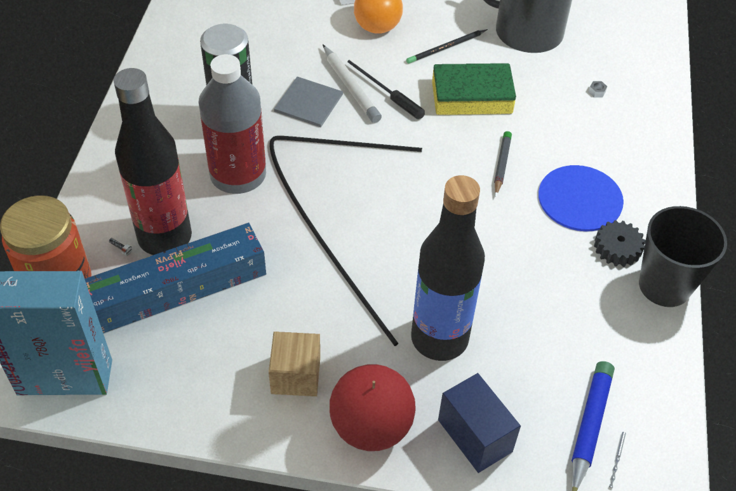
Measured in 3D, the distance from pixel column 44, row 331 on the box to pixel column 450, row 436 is 38.9 centimetres.
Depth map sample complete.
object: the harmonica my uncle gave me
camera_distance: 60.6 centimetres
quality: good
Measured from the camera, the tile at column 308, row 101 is 122.1 centimetres away.
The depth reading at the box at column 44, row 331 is 88.1 centimetres.
